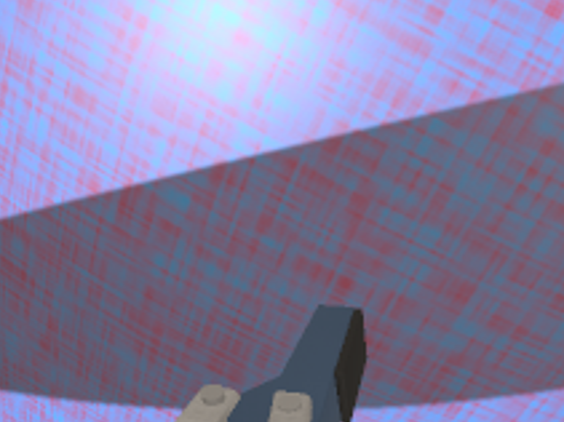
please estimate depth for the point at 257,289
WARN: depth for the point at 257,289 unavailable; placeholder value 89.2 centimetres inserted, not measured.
Close to 20.6 centimetres.
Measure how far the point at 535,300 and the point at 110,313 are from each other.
I get 14.8 centimetres.
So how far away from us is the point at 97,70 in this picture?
Roughly 19 centimetres from the viewpoint.
